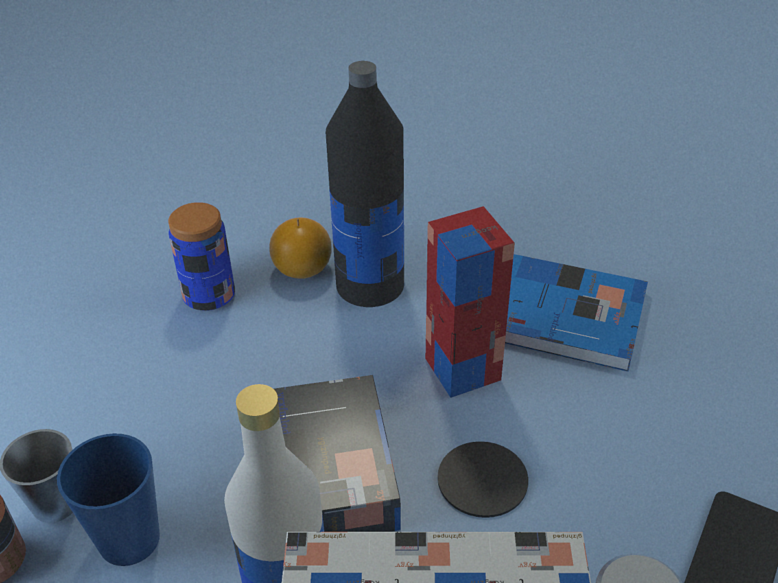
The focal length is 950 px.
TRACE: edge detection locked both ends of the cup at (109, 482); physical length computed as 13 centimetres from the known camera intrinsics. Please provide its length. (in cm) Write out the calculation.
Real size ≈ 13.0 cm (given)
Answer: 13.0 cm
